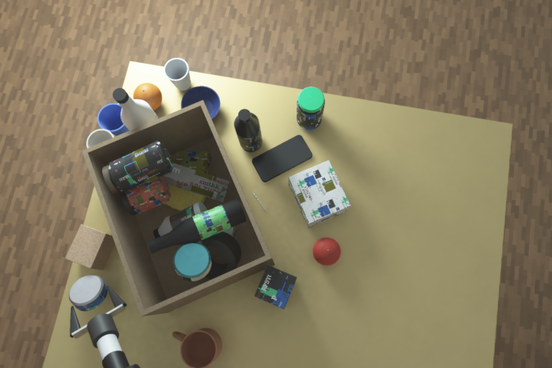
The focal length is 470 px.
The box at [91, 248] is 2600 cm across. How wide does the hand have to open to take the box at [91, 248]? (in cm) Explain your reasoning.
2600 cm can't be right, so I'll go by the picture.
Distance from the camera ≈ 119.1 cm
Opposite edges: (73, 241), (109, 255)
Size in the image = √((109 - 73)² + (255 - 241)²) = 39 px
Actual size = distance from the camera × size in the image / focal length = 119.1 × 39 / 470 = 9.9 cm
